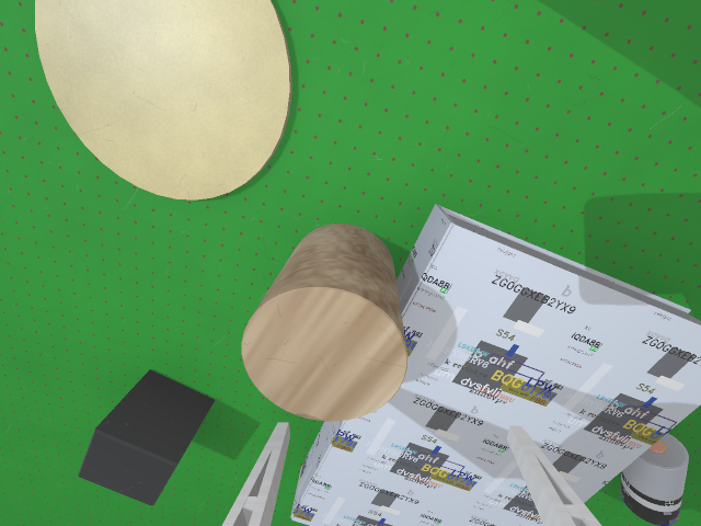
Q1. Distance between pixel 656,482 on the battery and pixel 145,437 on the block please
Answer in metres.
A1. 0.271 metres

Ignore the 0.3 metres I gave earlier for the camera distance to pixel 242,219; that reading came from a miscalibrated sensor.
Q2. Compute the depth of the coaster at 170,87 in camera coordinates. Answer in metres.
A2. 0.126 metres

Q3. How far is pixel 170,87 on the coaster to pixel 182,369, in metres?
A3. 0.153 metres

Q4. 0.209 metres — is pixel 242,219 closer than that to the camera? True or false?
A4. true

